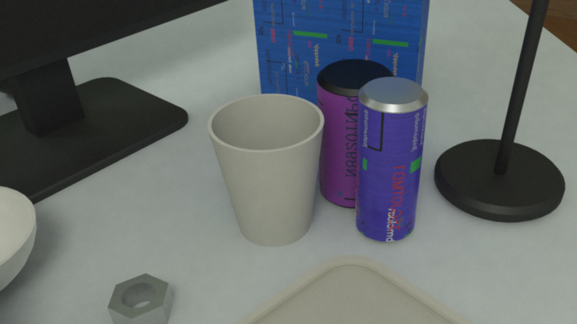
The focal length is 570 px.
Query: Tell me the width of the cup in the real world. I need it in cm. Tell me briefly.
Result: About 7.8 cm across.
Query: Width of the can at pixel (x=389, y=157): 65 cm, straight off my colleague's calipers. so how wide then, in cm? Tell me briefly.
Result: Roughly 5.1 cm. The 65 cm figure must have the wrong number or unit.
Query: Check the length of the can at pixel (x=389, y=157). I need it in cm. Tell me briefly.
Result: It comes to about 13.8 cm.
